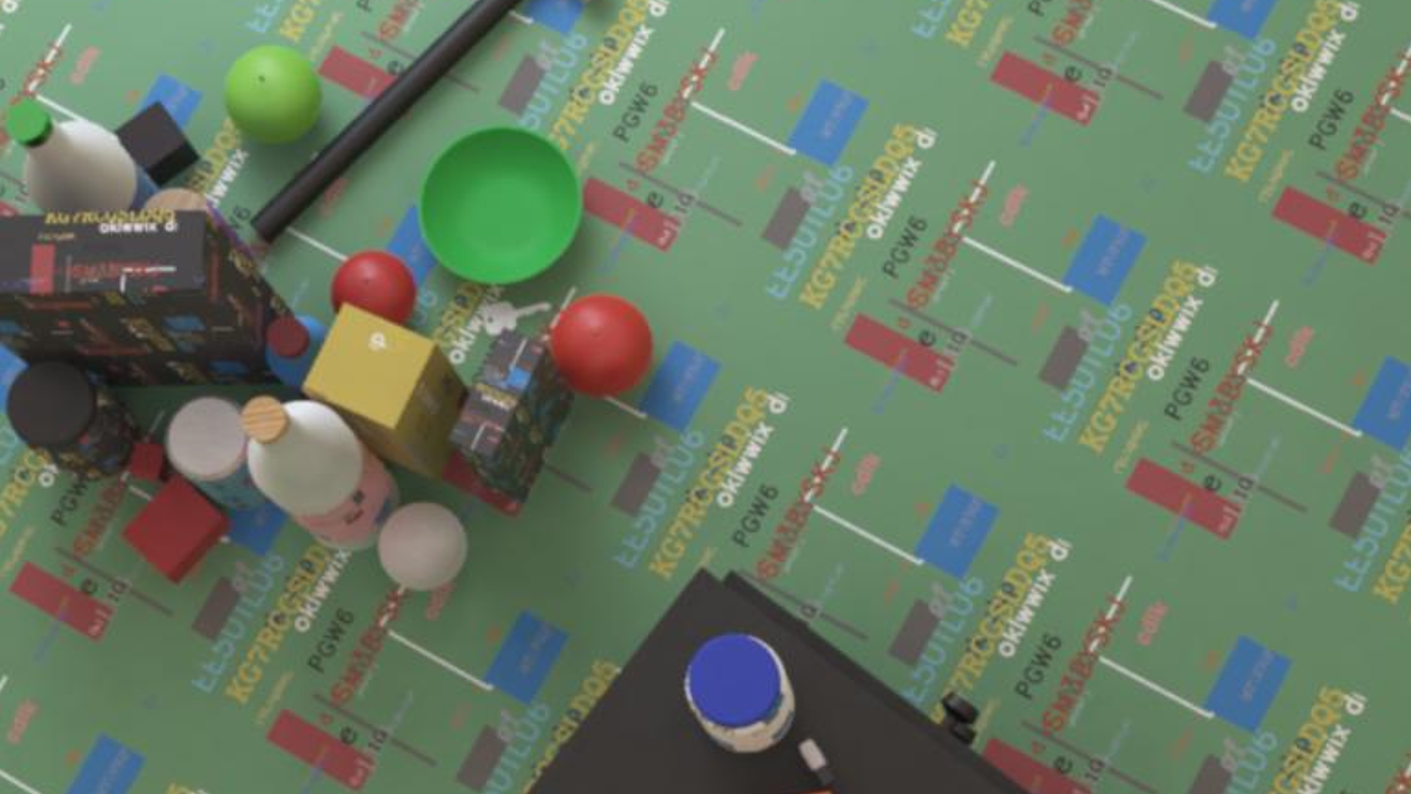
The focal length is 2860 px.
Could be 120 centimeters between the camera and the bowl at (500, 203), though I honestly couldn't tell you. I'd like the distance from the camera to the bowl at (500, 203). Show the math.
Physical size ~ 12.7 cm
Edge pixels: (419, 204), (581, 204)
Apparent size = 581 - 419 = 162 px
Distance = focal length * physical size / apparent size = 2860 * 12.7 / 162 = 224.2 cm
